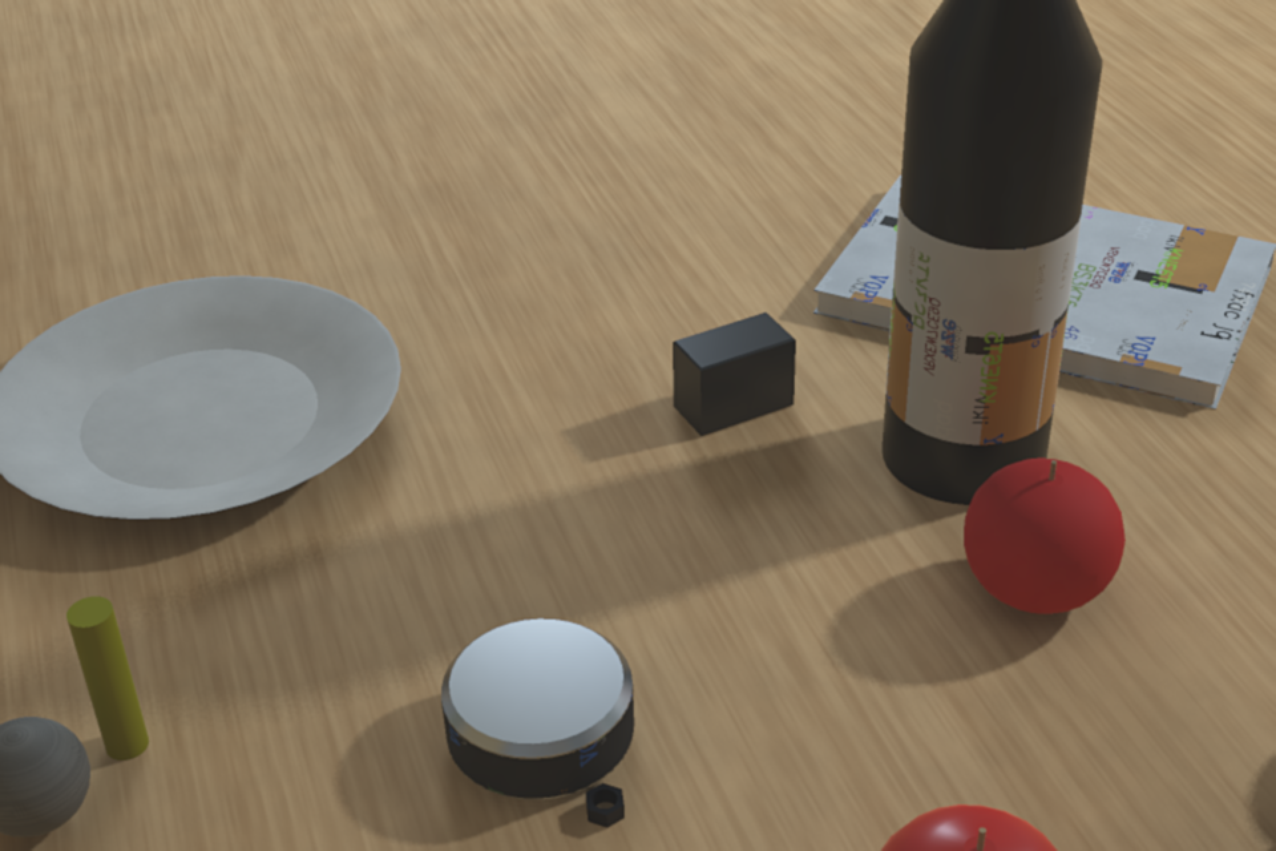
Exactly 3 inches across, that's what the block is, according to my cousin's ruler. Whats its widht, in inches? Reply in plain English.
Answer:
3 inches wide.
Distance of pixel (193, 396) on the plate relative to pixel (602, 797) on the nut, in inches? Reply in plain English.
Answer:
Straight line: 16 inches.
